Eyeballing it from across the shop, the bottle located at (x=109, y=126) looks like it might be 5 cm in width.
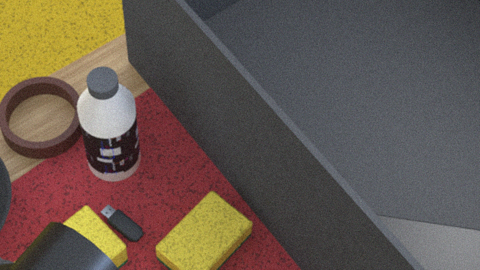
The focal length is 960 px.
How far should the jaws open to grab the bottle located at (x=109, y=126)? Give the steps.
Depth ≈ 95.8 cm
Opposite edges: (80, 127), (136, 120)
Span in the image = √((136 − 80)² + (127 − 120)²) = 56 px
Actual span = depth × span in the image / focal length = 95.8 × 56 / 960 = 5.6 cm
